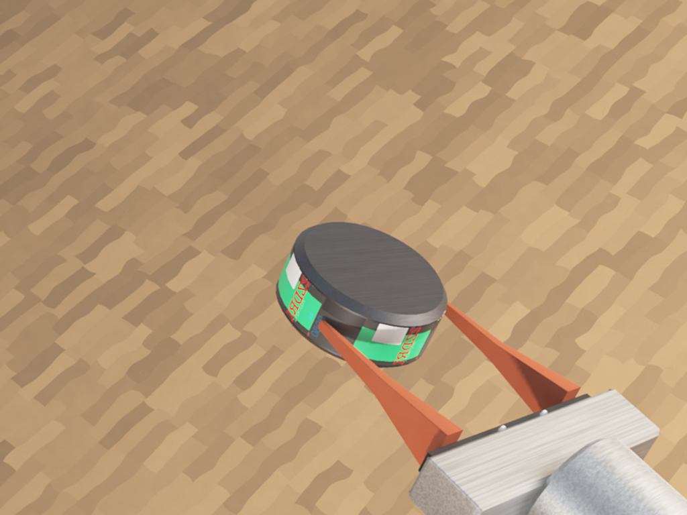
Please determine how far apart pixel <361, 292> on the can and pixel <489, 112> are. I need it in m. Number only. 1.888
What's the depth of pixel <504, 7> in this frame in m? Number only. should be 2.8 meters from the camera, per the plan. 2.817
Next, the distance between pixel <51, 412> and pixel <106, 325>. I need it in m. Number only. 0.17
